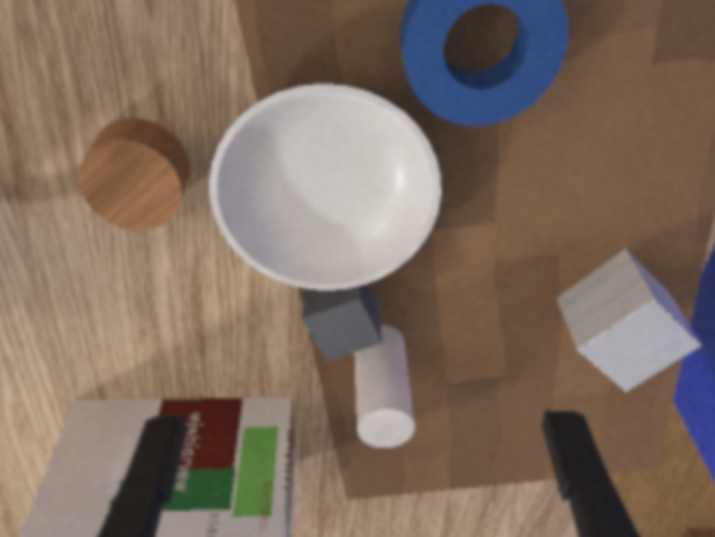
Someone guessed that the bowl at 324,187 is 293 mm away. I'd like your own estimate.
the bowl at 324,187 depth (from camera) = 325 mm
